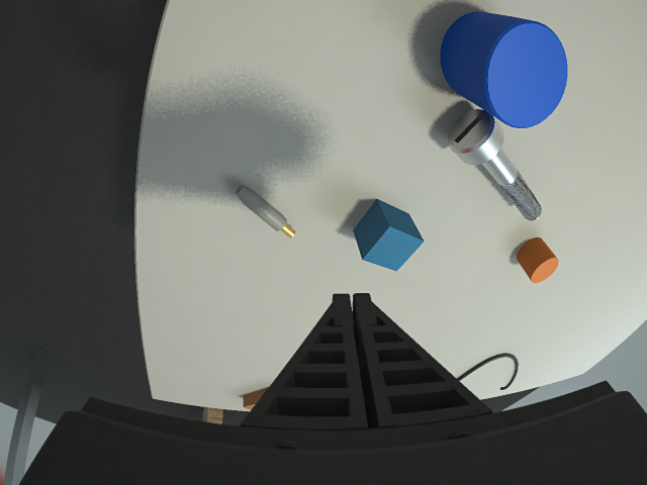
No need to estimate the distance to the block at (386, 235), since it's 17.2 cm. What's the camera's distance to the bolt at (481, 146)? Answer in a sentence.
The depth is 13.6 cm.
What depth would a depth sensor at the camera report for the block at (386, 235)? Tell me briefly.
17.2 cm, going by the figure you gave.
